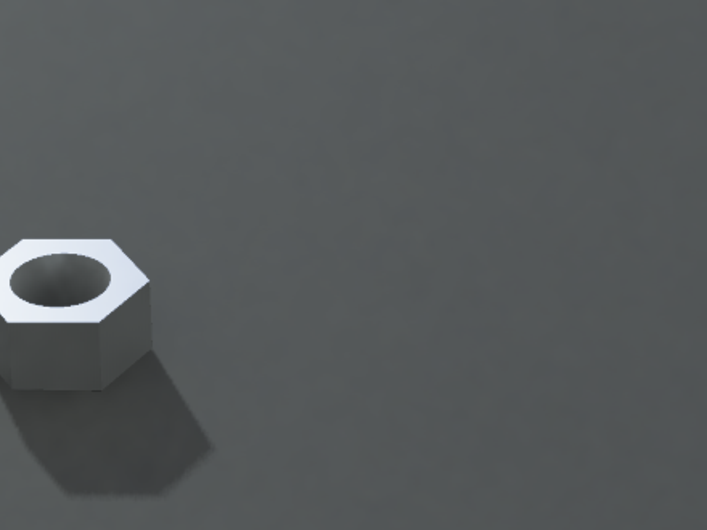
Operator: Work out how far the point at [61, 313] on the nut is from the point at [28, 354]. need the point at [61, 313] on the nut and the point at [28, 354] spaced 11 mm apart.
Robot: 9 mm
